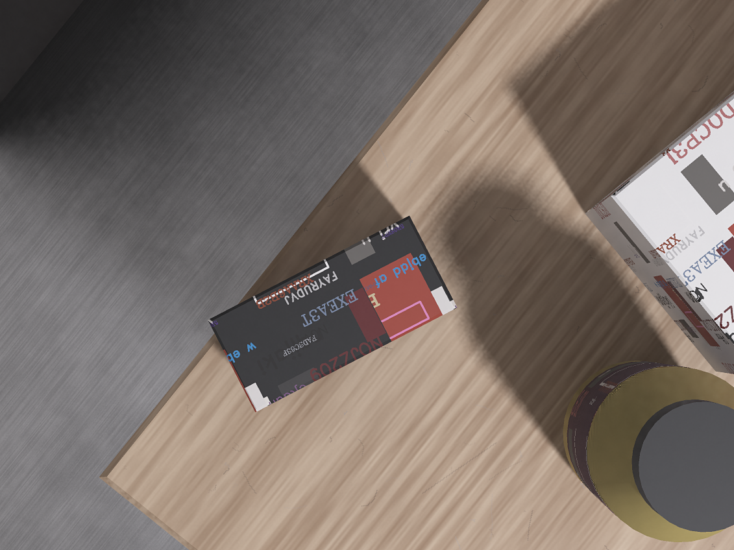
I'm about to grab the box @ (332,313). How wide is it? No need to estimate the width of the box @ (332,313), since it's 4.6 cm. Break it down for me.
Physical size = 4.6 cm, as given
Answer: 4.6 cm
